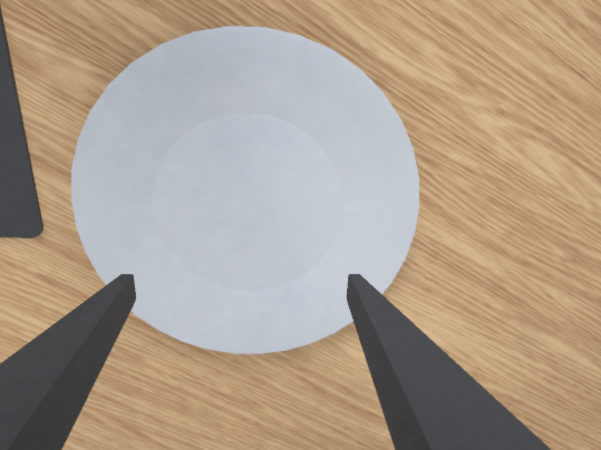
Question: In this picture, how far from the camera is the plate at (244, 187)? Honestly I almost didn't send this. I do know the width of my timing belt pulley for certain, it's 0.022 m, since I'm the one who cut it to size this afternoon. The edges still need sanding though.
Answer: 0.263 m

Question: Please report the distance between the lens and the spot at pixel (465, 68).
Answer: 0.248 m

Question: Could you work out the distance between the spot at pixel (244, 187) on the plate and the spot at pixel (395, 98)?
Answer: 0.114 m

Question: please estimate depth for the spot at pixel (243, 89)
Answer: 0.233 m

